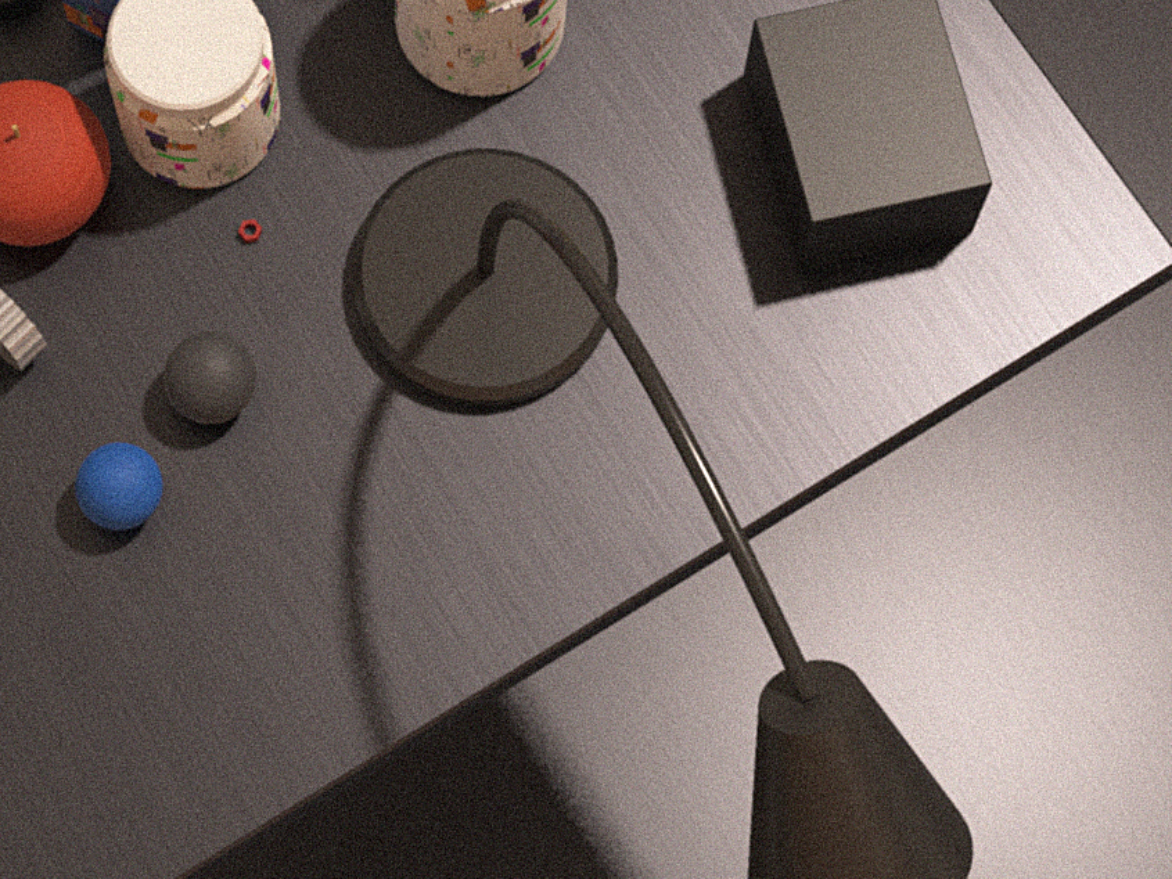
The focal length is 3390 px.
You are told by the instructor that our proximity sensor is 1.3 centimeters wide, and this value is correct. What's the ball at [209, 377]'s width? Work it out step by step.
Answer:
Distance ~ 155.1 cm
Endpoints: (164, 377), (255, 377)
Apparent span = 255 - 164 = 91 px
Actual span = distance * apparent span / focal length = 155.1 * 91 / 3390 = 4.2 cm
